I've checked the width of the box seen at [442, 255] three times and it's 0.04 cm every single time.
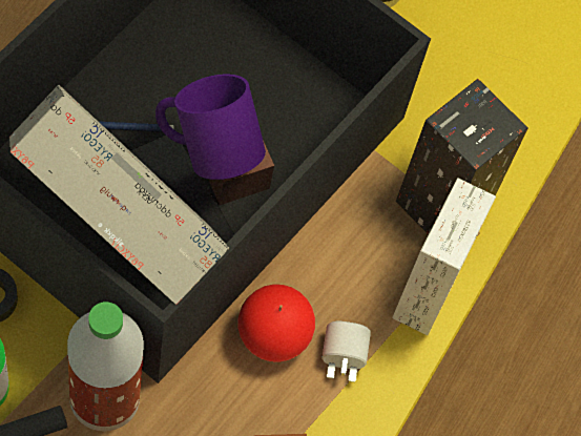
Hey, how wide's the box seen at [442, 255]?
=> Roughly 0.04 m. The 0.04 cm figure must have the wrong number or unit.
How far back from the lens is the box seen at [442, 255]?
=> 1.67 m
